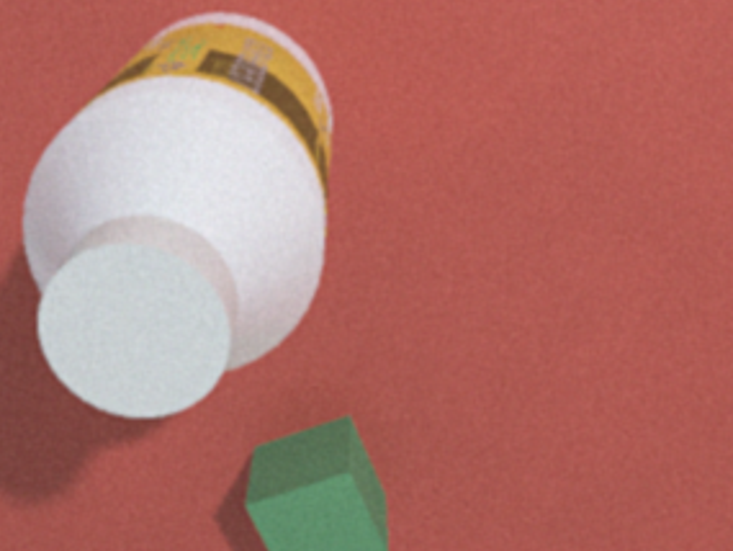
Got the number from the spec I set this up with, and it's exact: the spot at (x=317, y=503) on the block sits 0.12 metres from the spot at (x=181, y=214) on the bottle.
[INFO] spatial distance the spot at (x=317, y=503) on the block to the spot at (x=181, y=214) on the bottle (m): 0.12
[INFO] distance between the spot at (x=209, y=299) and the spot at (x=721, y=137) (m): 0.151
